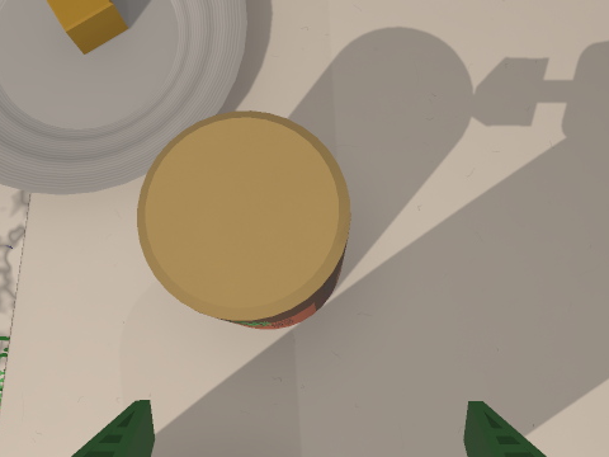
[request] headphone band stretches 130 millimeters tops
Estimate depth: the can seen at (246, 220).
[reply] about 216 millimeters
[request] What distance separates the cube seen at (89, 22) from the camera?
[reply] about 321 millimeters
